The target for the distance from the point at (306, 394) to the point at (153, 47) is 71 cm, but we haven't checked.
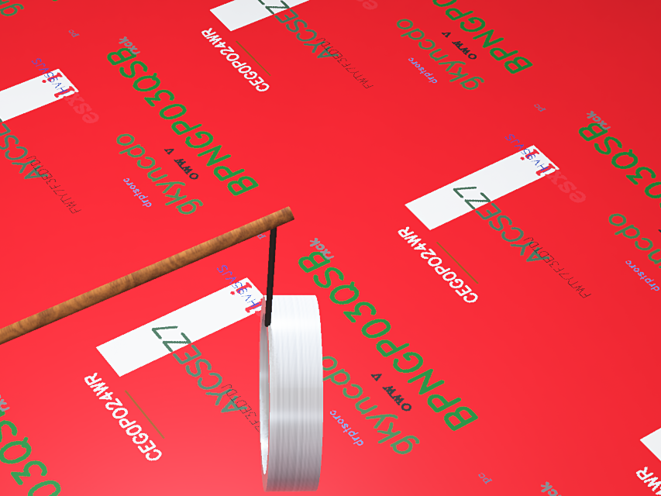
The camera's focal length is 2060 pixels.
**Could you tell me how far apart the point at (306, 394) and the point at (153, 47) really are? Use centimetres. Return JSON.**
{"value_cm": 61.4}

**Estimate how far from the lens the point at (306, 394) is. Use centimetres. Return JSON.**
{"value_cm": 92.9}

